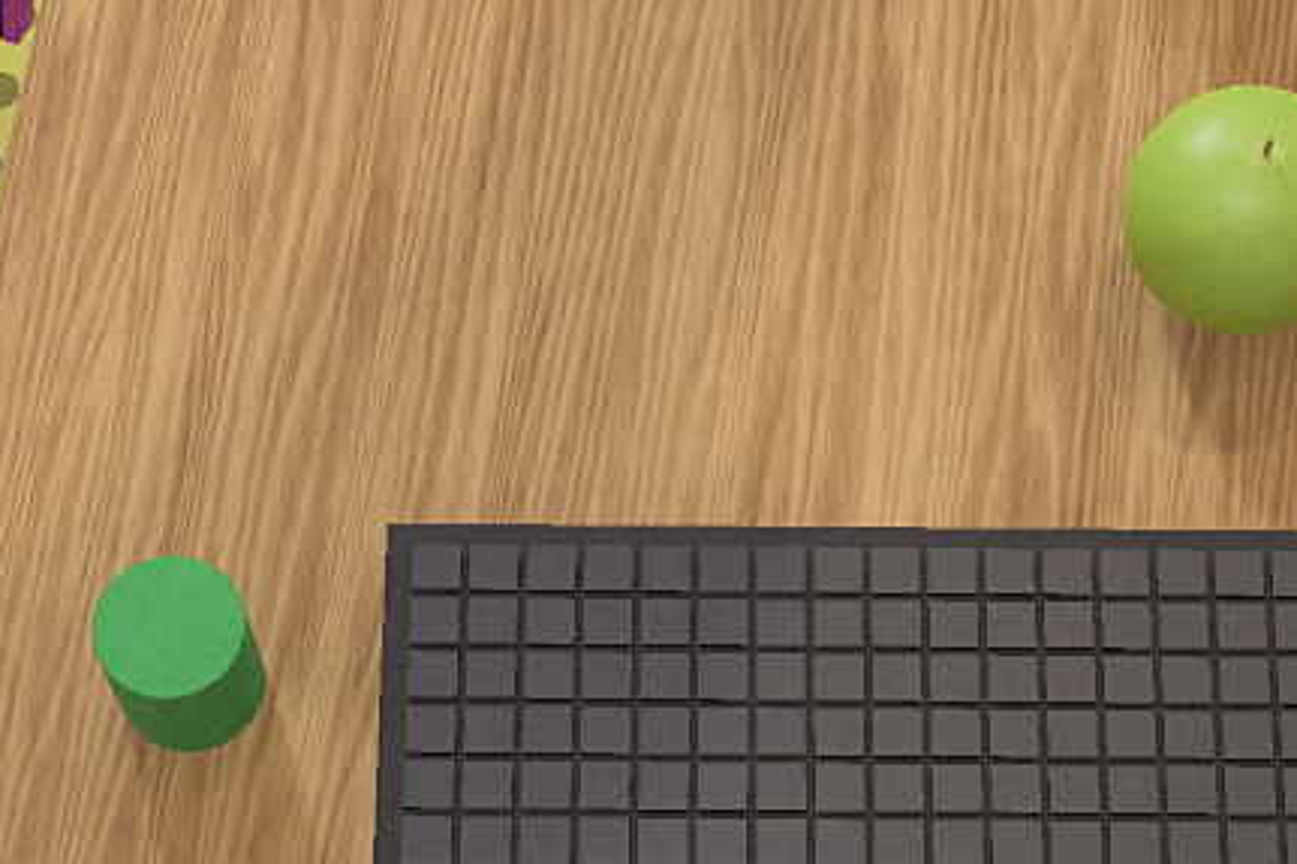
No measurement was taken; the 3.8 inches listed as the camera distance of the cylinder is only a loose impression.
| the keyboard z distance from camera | 41.5 inches |
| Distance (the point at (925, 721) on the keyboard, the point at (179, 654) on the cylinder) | 9.5 inches |
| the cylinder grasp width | 1.9 inches |
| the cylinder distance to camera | 40.1 inches |
